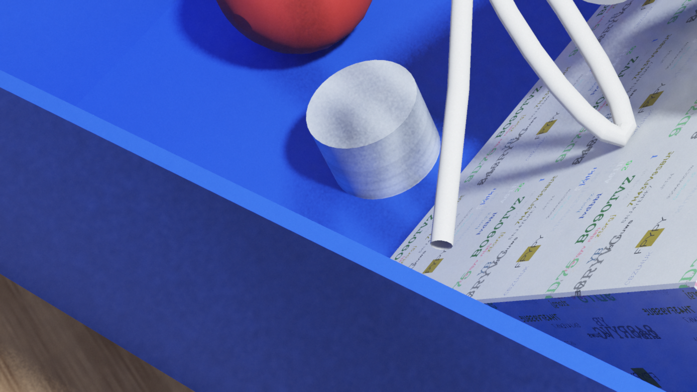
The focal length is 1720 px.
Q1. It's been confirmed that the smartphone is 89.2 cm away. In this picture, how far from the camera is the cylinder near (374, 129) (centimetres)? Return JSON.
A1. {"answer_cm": 60.1}

